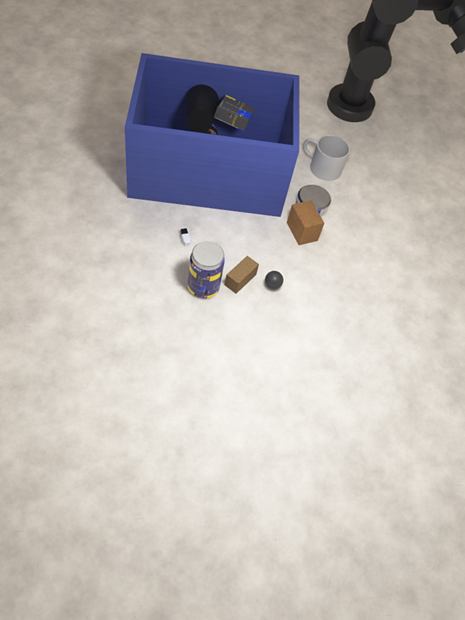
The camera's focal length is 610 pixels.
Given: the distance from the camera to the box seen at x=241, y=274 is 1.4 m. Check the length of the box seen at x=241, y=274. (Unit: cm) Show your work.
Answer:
Distance ≈ 140.0 cm (as stated)
Edge pixels: (227, 287), (255, 261)
Apparent span = √((255 - 227)² + (287 - 261)²) = 38 px
Physical span = distance · apparent span / focal length = 140.0 · 38 / 610 = 8.7 cm
